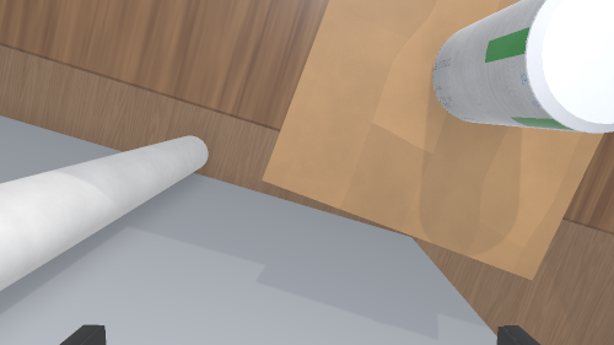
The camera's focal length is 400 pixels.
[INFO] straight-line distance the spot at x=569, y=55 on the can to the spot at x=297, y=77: 164 mm
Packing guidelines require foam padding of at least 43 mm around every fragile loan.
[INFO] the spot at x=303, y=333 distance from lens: 455 mm
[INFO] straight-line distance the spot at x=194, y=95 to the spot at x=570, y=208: 286 mm
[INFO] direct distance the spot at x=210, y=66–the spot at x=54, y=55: 104 mm
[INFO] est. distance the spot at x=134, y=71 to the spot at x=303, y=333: 331 mm
